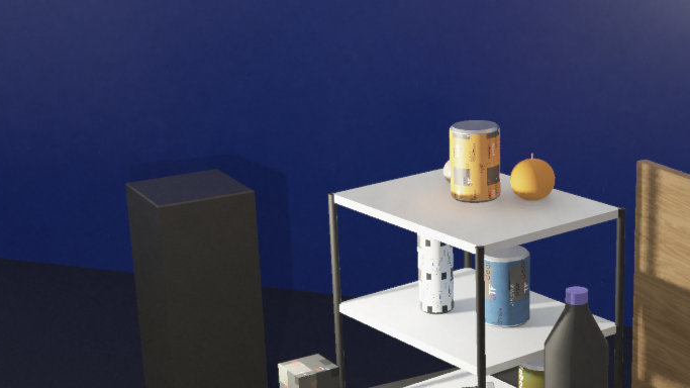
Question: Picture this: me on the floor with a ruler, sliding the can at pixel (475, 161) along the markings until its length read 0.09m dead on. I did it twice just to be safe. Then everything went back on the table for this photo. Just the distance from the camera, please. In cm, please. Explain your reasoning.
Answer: Real size = 9.0 cm (your figure)
Opposite edges: (474, 120), (474, 202)
Size in pixels = 202 − 120 = 82 px
Focal length ≈ 1480 px
Distance = focal length × real size / size in pixels = 1480 × 9.0 / 82 = 162.4 cm
